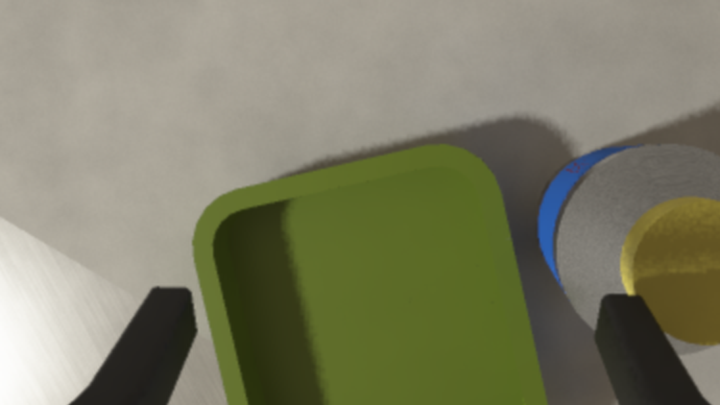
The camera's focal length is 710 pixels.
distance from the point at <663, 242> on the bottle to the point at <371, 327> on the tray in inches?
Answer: 6 inches
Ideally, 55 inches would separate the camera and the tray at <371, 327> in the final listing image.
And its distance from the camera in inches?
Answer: 11 inches
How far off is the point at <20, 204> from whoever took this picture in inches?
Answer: 11 inches
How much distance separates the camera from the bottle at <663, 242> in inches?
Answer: 6 inches
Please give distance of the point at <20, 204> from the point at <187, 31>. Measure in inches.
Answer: 4 inches
